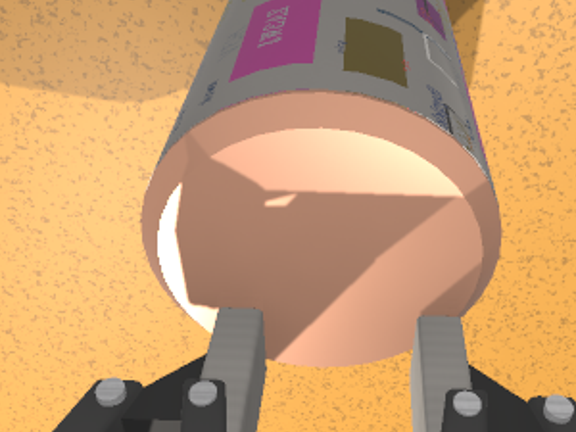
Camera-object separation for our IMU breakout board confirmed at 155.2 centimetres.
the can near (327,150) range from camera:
10.3 centimetres
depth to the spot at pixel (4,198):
27.9 centimetres
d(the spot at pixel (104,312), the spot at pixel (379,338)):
21.5 centimetres
